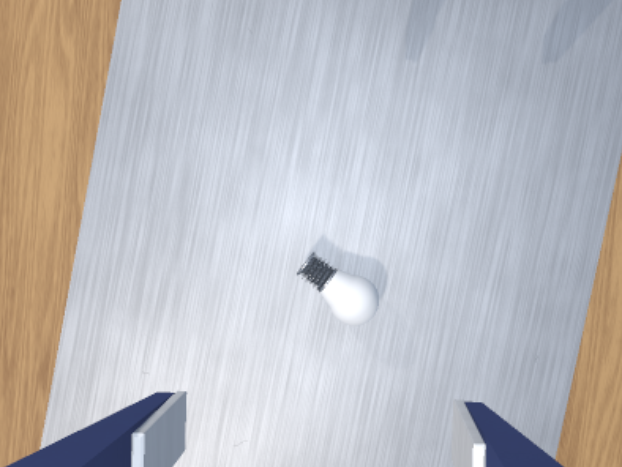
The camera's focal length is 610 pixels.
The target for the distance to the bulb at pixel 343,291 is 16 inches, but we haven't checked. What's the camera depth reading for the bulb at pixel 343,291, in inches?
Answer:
13.3 inches
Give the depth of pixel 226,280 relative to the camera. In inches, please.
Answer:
14.4 inches
